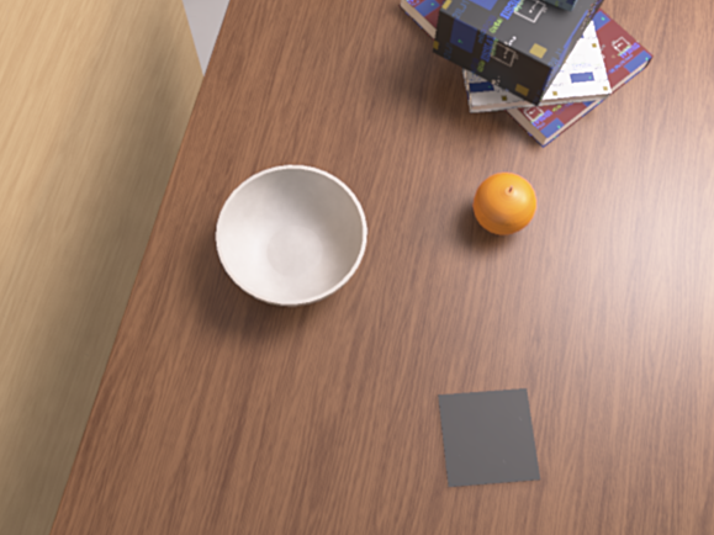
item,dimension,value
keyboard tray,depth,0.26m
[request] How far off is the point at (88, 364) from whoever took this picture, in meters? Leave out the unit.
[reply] 1.21
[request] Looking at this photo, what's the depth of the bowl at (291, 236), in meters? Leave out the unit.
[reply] 0.82
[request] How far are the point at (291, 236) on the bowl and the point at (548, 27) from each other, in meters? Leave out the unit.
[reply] 0.32
